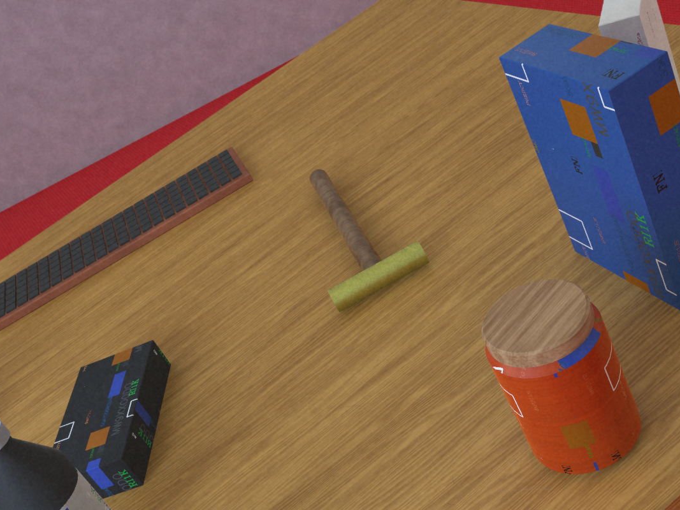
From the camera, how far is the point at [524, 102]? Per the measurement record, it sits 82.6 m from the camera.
I think there's been a mix-up: it looks like 82.6 centimeters, not 82.6 m.

